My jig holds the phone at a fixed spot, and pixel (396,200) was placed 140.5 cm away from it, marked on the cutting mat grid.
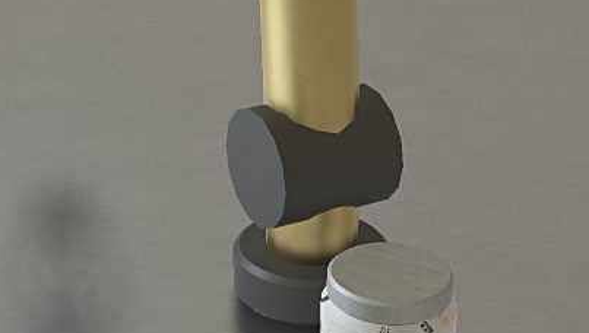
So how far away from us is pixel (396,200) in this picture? 140.5 cm
